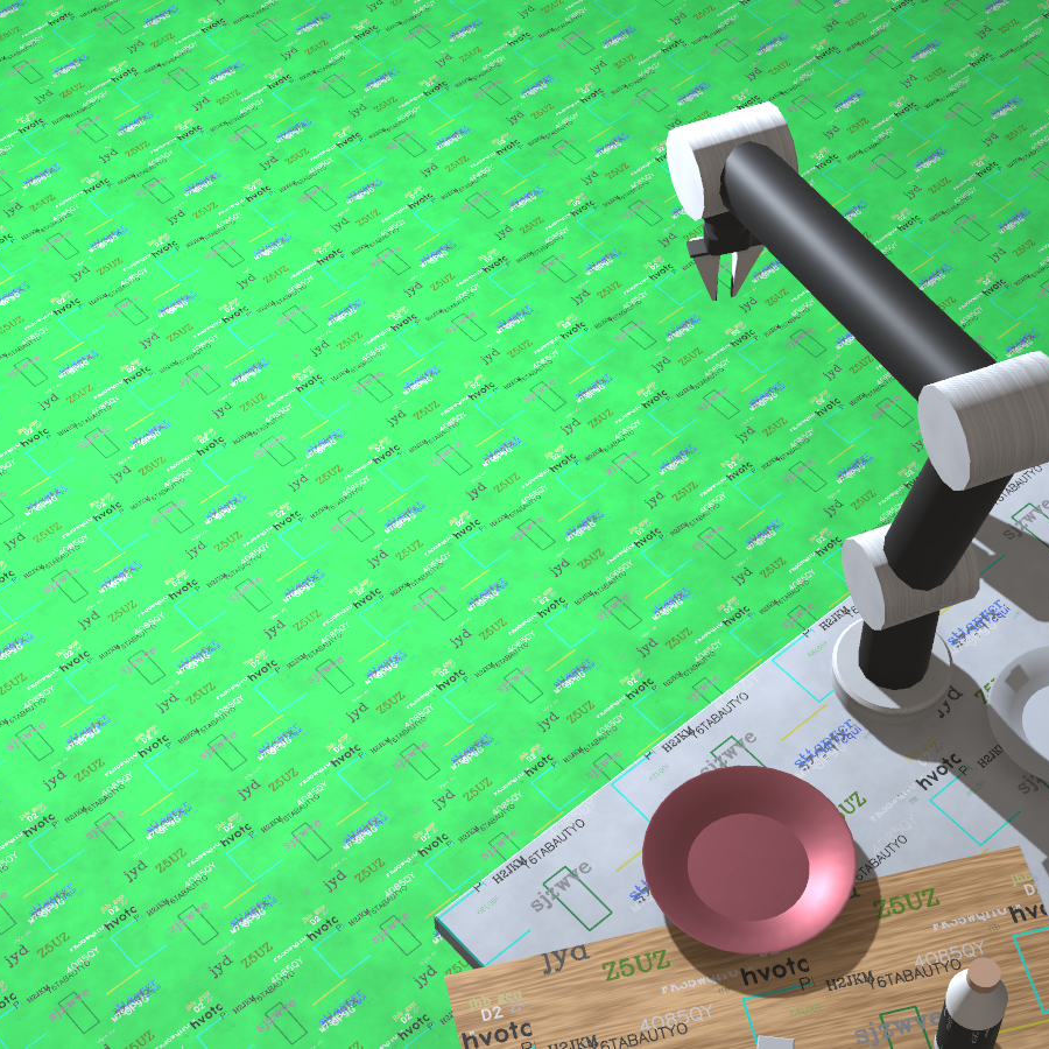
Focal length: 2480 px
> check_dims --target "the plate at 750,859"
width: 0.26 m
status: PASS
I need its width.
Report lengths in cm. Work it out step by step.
Real size ≈ 26.0 cm (as stated)
No estimate is needed, so the answer is 26.0 cm.
